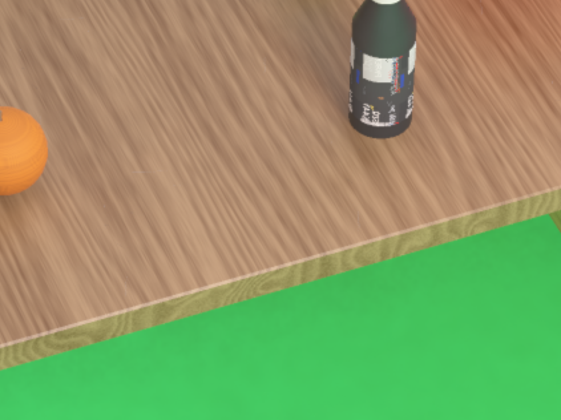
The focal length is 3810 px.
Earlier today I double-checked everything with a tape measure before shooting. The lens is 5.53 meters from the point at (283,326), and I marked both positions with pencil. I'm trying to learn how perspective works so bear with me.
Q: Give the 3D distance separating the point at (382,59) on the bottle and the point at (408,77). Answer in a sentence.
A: In the real scene, the point at (382,59) on the bottle and the point at (408,77) are separated by 0.05 meters, point to point.
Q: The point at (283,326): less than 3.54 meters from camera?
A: No
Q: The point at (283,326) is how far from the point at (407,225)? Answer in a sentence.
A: Between the point at (407,225) and the point at (283,326), the distance is 1.26 meters.
